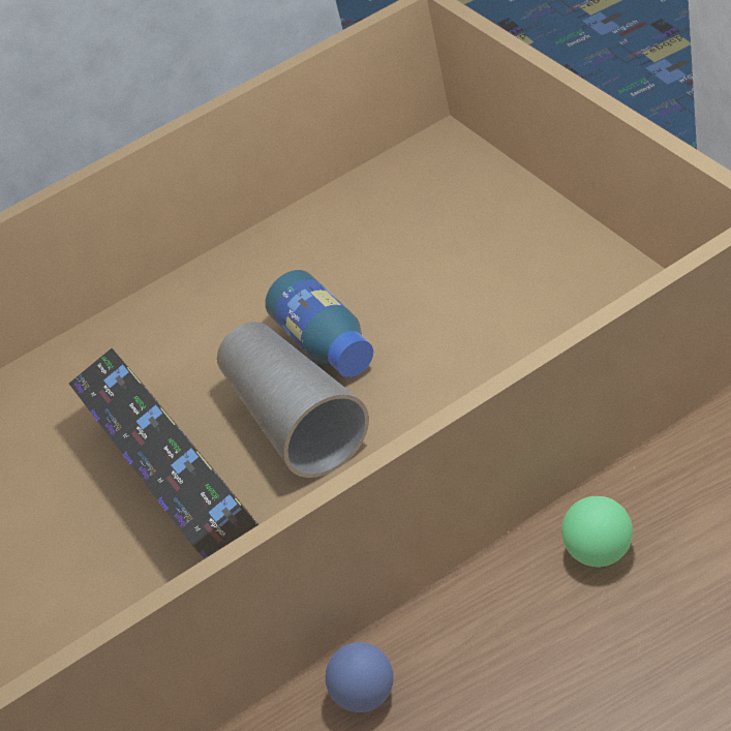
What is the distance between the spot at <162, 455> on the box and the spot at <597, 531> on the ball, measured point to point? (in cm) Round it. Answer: approx 29 cm
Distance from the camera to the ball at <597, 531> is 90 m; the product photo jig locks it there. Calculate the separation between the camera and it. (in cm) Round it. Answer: About 90 cm, going by the photo. Is 90 m a typo?
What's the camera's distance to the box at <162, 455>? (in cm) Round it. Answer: It's about 99 cm away.
